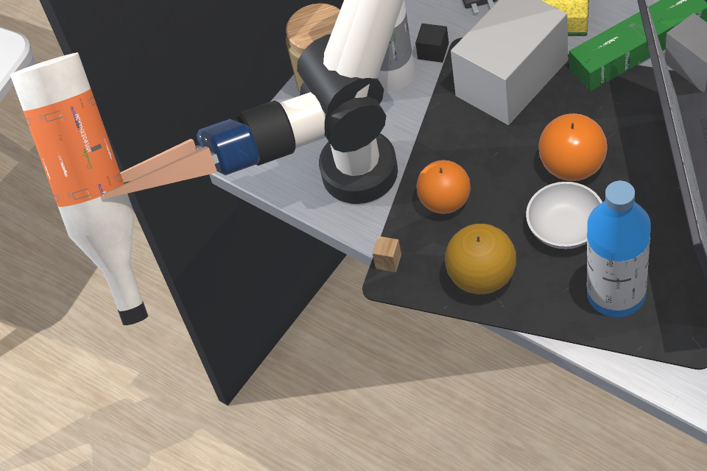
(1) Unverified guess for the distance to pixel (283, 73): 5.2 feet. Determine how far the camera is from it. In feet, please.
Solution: 7.4 feet.
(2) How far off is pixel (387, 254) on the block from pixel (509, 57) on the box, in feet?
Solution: 0.9 feet.
